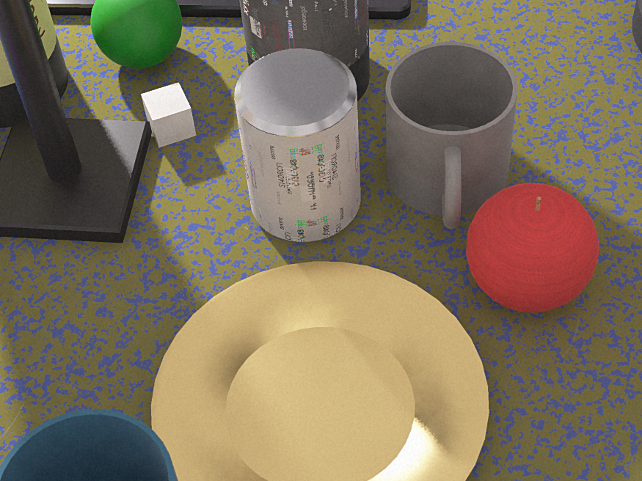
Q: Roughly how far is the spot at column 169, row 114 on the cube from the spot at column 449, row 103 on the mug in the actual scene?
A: It's about 19.3 centimeters.
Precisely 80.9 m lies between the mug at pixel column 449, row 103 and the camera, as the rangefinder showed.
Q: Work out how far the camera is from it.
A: That 80.9 m doesn't fit this picture. I'd estimate 80.9 centimeters.
